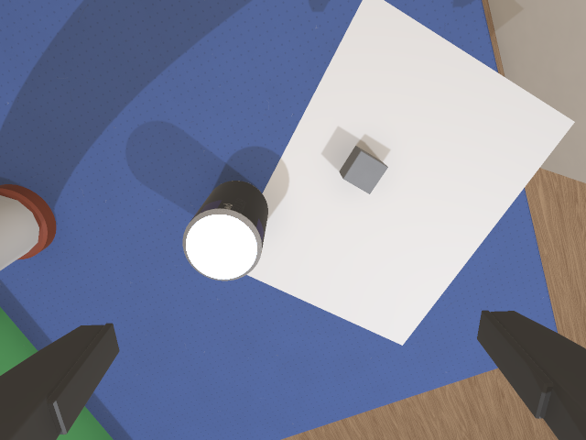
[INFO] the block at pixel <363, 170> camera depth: 39 centimeters.
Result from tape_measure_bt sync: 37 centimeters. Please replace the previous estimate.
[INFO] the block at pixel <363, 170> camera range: 37 centimeters.
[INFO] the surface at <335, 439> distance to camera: 141 centimeters.
